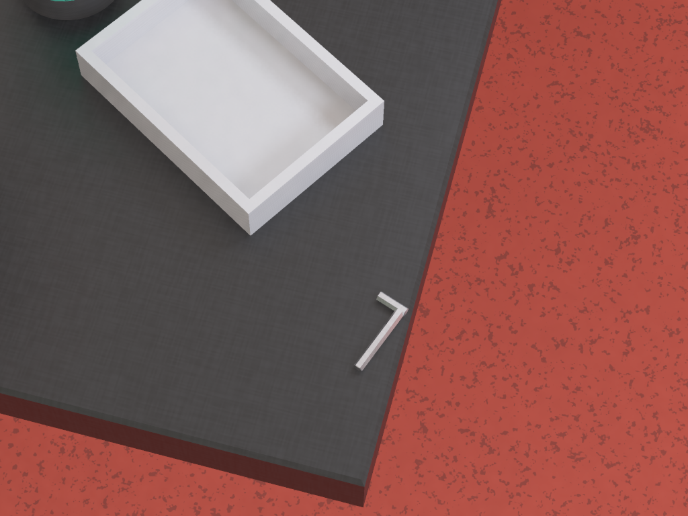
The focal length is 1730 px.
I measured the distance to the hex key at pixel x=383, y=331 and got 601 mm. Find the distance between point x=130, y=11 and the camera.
The distance between the lens and point x=130, y=11 is 642 mm.
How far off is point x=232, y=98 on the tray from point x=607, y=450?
The direct distance between point x=232, y=98 on the tray and point x=607, y=450 works out to 641 mm.
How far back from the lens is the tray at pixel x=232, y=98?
The range from the camera to the tray at pixel x=232, y=98 is 643 mm.
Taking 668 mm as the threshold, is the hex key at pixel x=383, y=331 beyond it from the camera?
No
